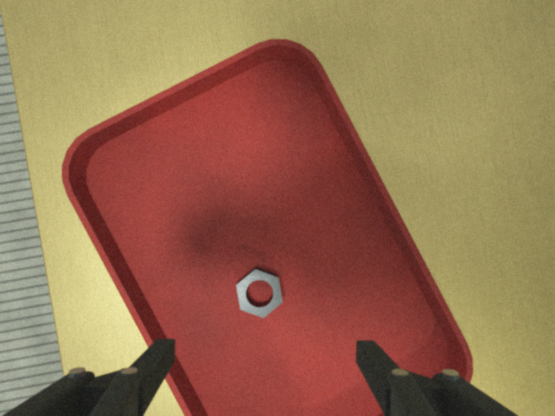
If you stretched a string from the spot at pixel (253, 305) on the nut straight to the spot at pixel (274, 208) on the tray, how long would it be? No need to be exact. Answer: 0.08m
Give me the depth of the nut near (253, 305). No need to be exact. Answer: 0.31m
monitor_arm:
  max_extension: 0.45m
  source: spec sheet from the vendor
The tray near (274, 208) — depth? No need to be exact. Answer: 0.33m
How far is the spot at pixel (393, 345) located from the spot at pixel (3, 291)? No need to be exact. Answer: 1.1m
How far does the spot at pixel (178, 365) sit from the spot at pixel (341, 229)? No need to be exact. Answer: 0.16m
